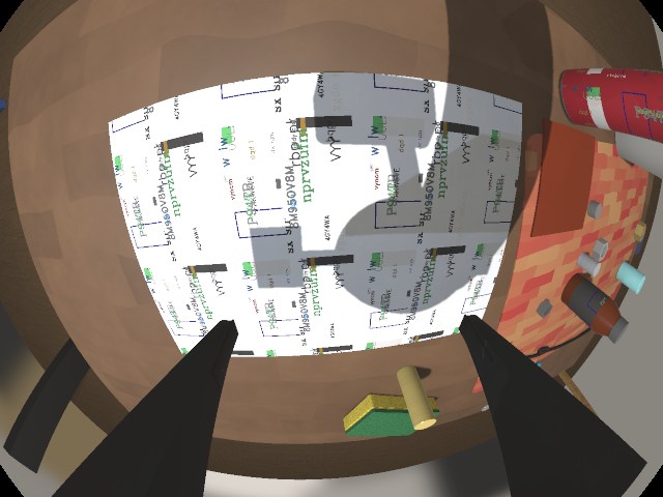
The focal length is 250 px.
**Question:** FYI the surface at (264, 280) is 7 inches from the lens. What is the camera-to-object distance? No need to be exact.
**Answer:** 7 inches

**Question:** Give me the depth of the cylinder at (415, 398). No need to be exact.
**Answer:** approx. 8 inches

